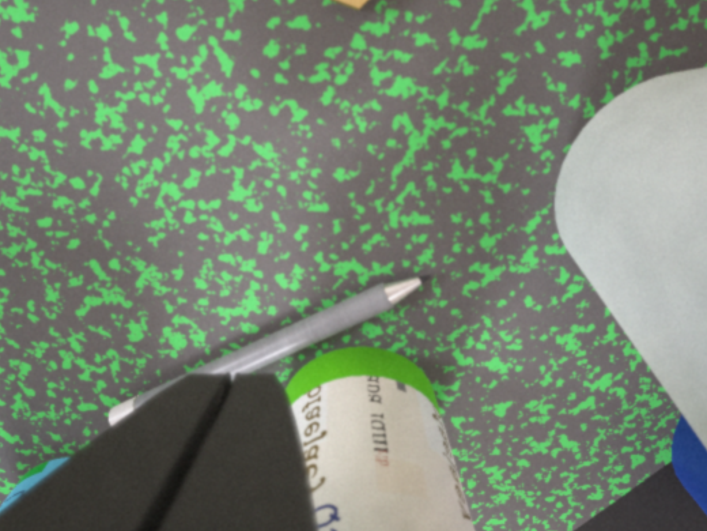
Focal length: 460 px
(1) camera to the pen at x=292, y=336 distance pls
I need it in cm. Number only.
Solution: 14.1
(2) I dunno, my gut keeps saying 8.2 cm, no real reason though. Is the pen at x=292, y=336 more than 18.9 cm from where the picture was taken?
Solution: No
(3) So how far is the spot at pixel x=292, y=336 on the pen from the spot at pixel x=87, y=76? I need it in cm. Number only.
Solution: 8.9
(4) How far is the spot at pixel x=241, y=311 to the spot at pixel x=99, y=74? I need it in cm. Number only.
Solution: 7.6
